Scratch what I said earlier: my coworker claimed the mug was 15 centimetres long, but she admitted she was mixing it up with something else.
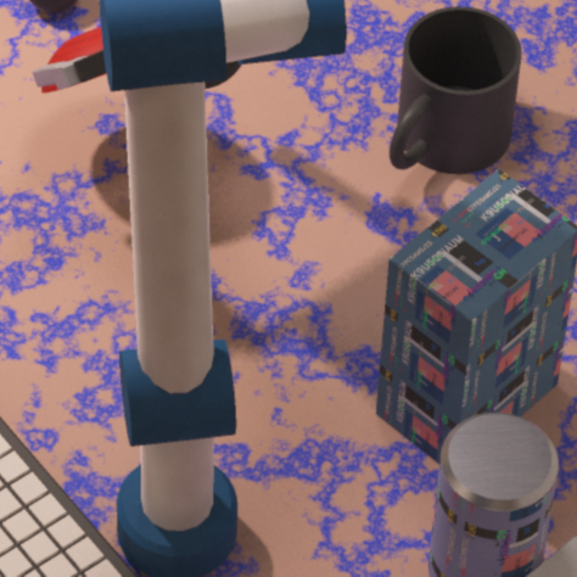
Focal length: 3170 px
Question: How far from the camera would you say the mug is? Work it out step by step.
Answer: True size: about 10.9 cm
Opposite edges: (446, 173), (469, 8)
Apparent size = sqrt((469 - 446)^2 + (173 - 8)^2) = 167 px
Distance from the camera = focal length * true size / apparent size = 3170 * 10.9 / 167 = 206.9 cm
